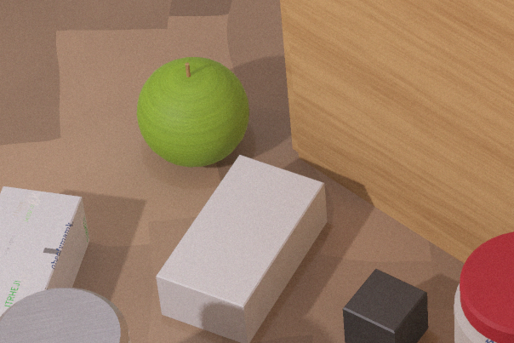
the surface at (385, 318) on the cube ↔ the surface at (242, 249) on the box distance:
0.3 ft
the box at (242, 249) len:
0.4 ft
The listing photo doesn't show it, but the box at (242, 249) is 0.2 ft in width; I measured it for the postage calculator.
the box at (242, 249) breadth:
0.2 ft
